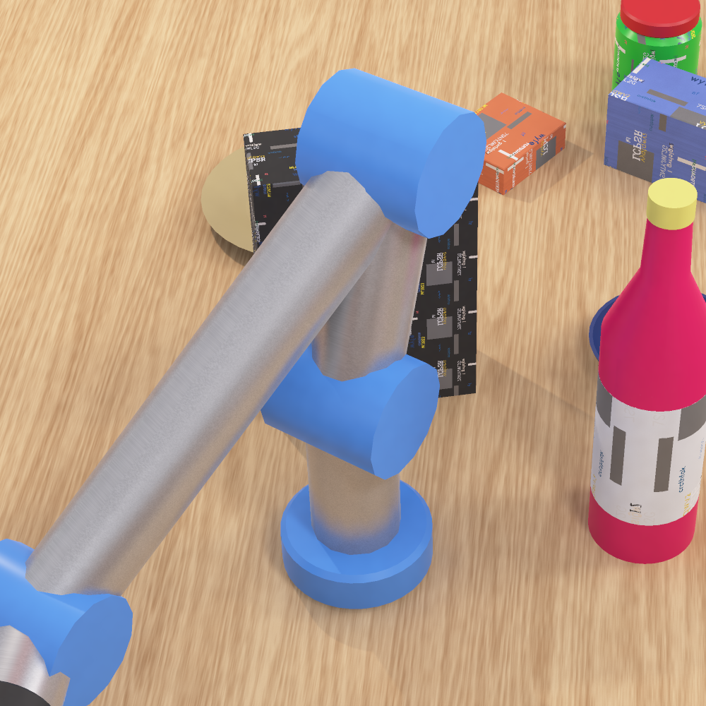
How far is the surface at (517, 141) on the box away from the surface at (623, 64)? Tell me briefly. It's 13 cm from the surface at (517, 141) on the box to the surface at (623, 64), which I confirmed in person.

It comes to 13 cm.

